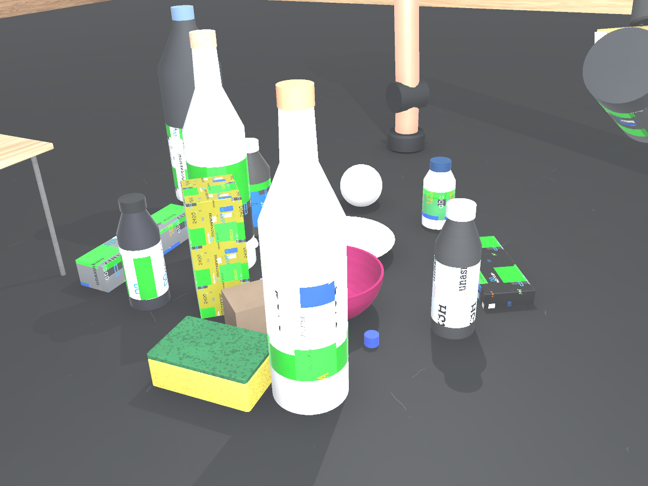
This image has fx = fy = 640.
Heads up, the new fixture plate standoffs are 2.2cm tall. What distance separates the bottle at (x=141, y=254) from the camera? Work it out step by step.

True span ≈ 4.7 cm
Edge pixels: (120, 255), (162, 247)
Apparent span = √((162 − 120)² + (255 − 247)²) = 43 px
Distance = focal length × true span ÷ apparent span = 640 × 4.7 ÷ 43 = 70.0 cm
